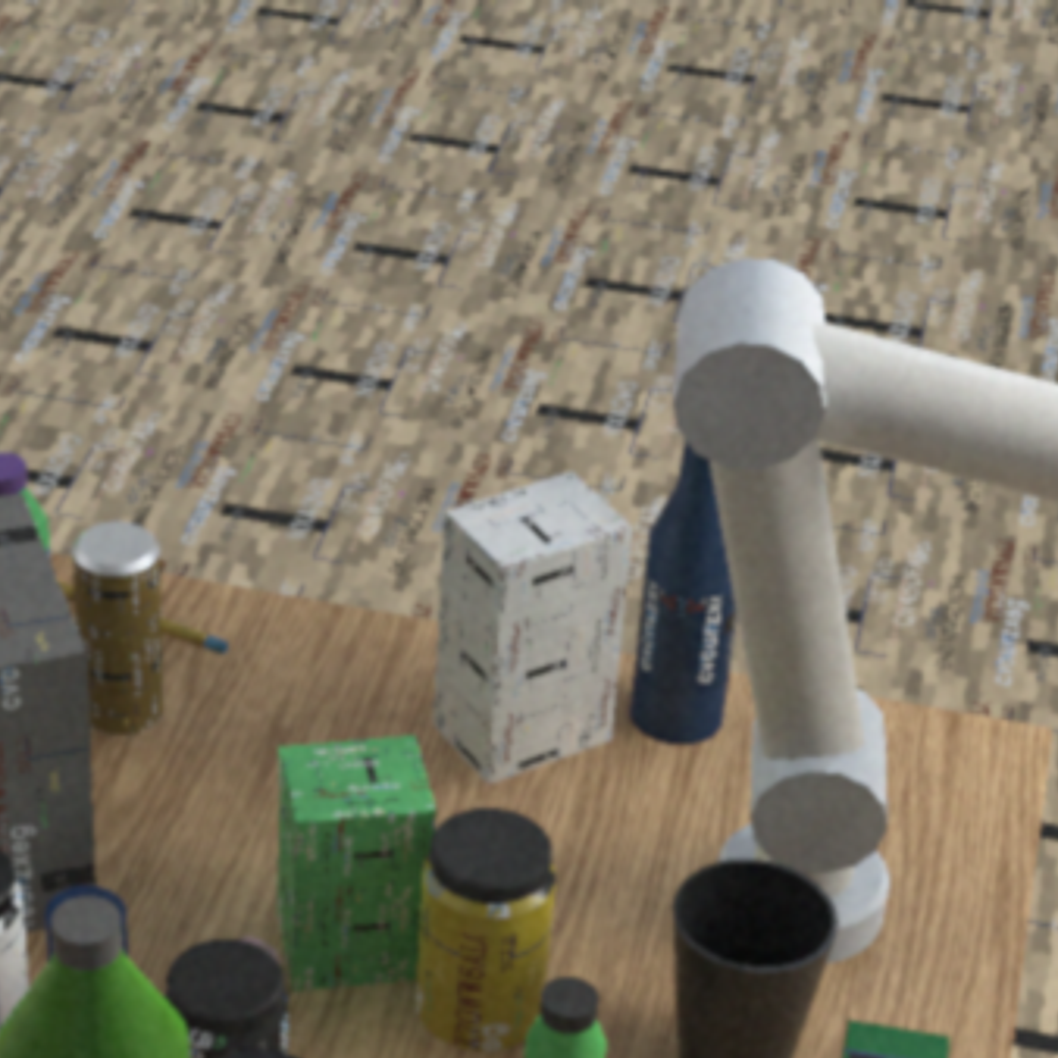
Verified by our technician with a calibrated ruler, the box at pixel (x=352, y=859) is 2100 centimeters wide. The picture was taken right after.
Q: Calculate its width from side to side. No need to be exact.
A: About 8 centimeters, going by the photo. Is 2100 centimeters a typo?
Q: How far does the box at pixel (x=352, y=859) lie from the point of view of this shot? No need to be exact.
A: 167 centimeters.
